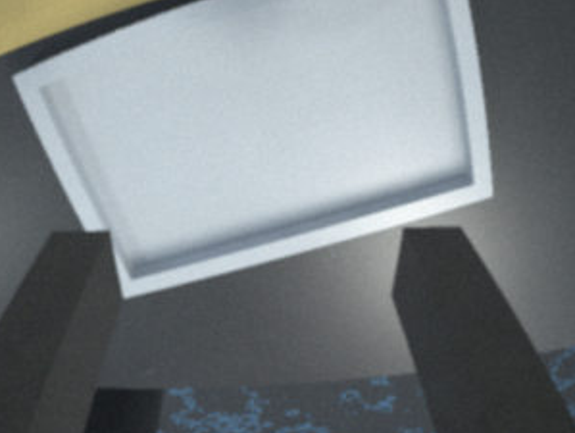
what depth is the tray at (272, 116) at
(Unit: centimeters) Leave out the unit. 16.5
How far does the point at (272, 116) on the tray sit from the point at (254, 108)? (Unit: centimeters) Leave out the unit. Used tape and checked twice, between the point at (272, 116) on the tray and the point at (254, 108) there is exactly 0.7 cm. 0.7
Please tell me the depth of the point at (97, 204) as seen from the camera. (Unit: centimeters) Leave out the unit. 18.4
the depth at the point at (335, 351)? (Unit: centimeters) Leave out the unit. 24.3
